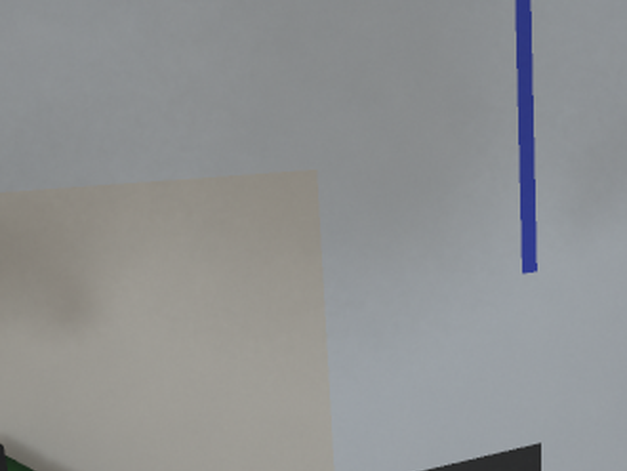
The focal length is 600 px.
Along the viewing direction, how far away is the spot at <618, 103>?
6.2 inches
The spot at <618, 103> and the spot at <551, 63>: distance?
1 inch
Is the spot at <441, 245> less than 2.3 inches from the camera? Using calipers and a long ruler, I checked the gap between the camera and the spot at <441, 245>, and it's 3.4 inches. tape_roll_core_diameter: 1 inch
No
